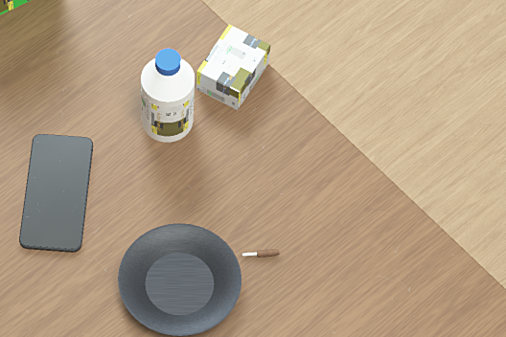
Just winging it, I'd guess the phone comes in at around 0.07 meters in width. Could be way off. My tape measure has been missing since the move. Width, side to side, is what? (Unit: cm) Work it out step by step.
Distance ≈ 198.6 cm
Edges: (26, 189), (86, 196)
Span in the image = √((86 - 26)² + (196 - 189)²) = 60 px
Focal length ≈ 1630 px
True span = distance · span in the image / focal length = 198.6 · 60 / 1630 = 7.3 cm
